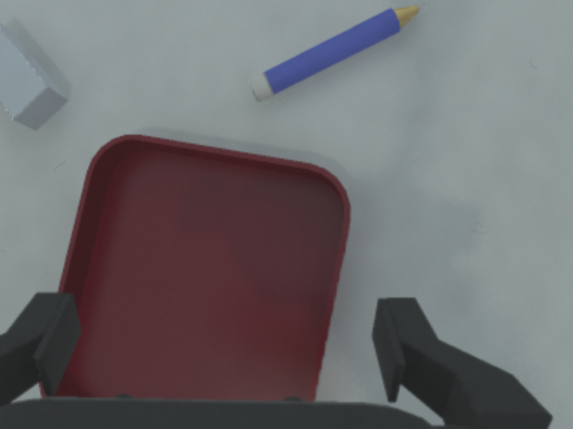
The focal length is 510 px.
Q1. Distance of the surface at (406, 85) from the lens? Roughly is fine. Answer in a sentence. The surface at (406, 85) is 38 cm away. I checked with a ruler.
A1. Along the camera's viewing axis, the surface at (406, 85) is 38 cm out.

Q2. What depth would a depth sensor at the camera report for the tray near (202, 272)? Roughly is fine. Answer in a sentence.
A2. The distance between the lens and the tray near (202, 272) is 37 cm.

